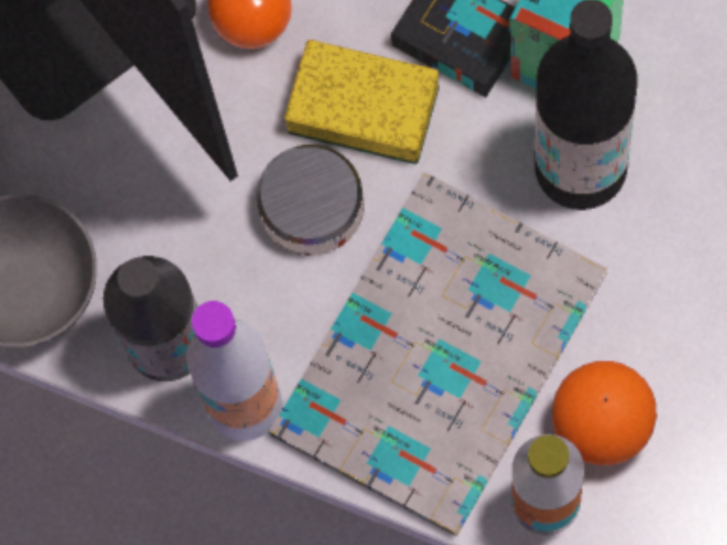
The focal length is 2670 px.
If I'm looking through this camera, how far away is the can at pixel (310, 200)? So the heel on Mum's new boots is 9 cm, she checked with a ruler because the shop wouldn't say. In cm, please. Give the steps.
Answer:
Physical size ≈ 8.4 cm
Endpoints: (258, 200), (363, 200)
Apparent size = 363 - 258 = 105 px
Depth = focal length · physical size / apparent size = 2670 · 8.4 / 105 = 213.6 cm
